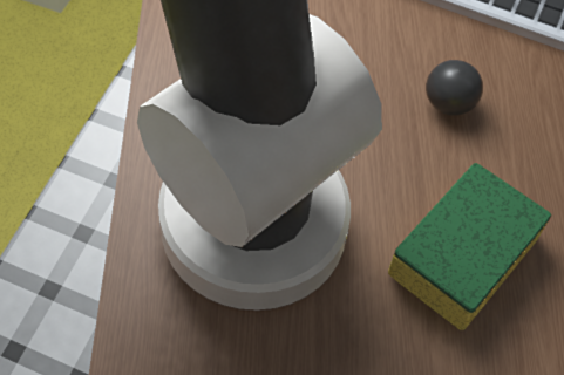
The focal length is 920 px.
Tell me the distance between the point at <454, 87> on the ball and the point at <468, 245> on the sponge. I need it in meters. 0.13 meters.
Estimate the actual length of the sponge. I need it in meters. 0.101 meters.
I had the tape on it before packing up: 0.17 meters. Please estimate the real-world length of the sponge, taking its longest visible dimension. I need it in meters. 0.17 meters.
